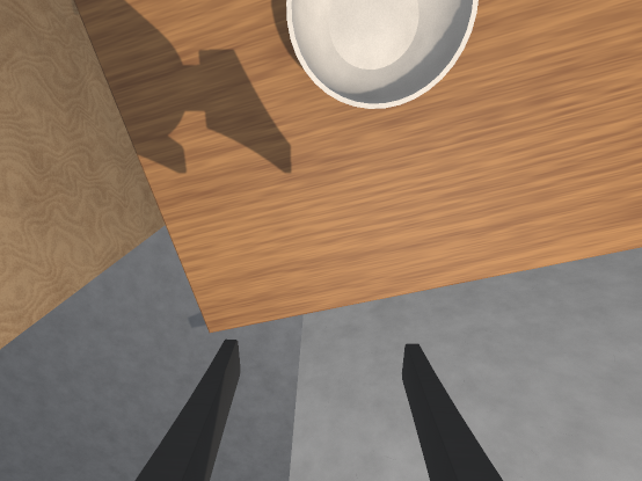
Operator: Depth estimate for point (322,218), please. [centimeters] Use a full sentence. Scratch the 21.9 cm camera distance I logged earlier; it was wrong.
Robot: The distance between the lens and point (322,218) is 29 cm.
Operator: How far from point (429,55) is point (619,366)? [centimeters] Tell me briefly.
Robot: Straight-line distance, point (619,366) to point (429,55): 58.4 cm.
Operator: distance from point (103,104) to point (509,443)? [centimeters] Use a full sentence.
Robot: A string stretched from point (103,104) to point (509,443) would measure 96.7 cm.
